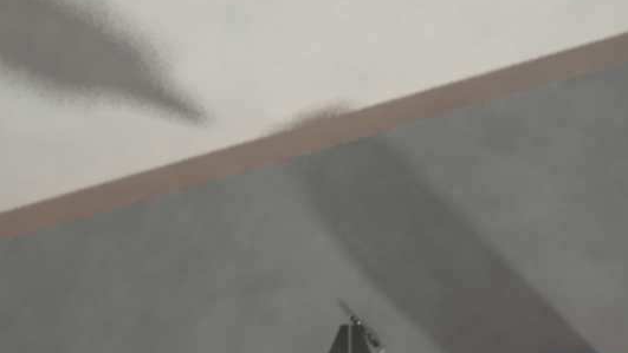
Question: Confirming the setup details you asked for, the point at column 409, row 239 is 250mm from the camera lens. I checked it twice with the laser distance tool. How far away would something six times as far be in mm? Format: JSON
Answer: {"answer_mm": 1500}

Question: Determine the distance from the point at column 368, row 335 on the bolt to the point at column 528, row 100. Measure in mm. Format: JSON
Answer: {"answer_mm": 256}

